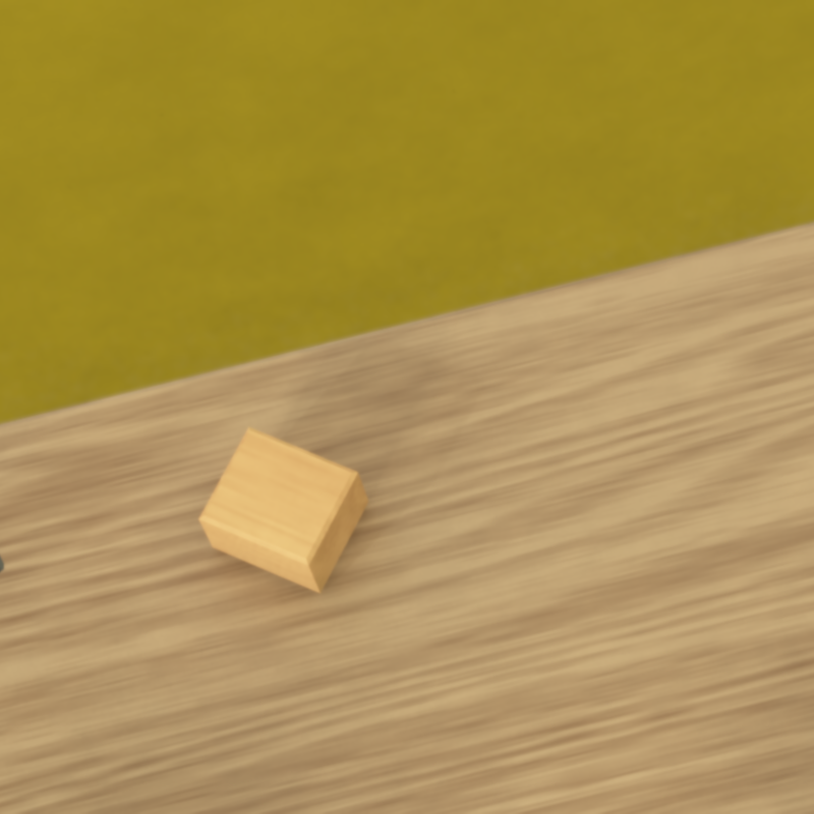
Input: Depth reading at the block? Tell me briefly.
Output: The distance between the lens and the block is 818 millimeters.
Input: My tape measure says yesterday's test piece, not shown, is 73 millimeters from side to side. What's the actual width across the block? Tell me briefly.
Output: In reality, the block is 35 millimeters wide.
